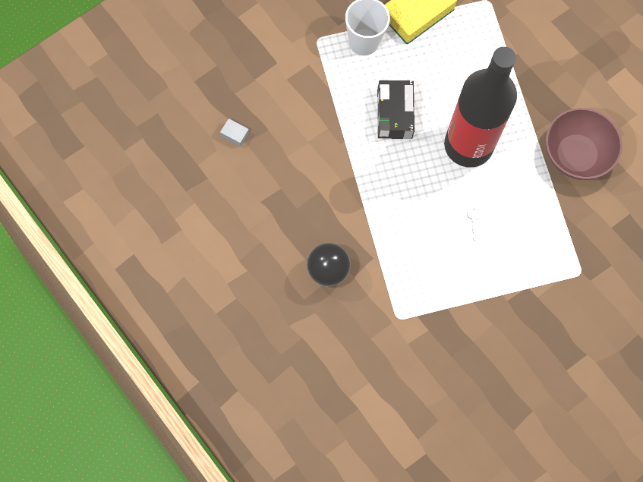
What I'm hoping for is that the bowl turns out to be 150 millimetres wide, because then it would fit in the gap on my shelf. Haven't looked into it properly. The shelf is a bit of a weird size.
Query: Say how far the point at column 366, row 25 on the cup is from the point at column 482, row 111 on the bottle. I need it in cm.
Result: 32
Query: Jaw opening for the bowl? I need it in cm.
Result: 11
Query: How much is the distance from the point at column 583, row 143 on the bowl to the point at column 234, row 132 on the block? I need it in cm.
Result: 53
